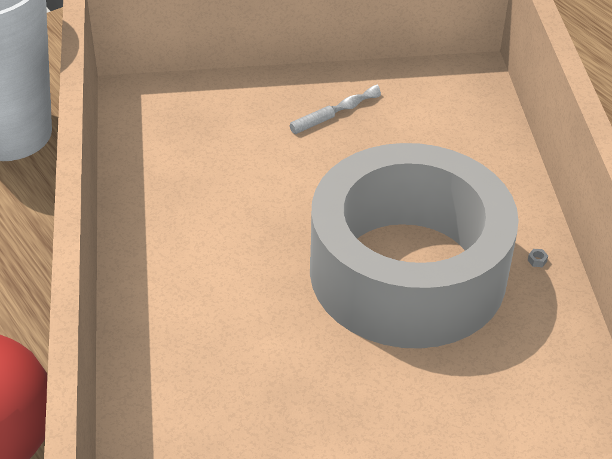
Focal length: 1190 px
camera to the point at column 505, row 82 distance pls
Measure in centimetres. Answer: 79.2 centimetres.
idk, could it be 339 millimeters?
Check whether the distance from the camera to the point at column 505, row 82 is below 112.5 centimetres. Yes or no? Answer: Yes.
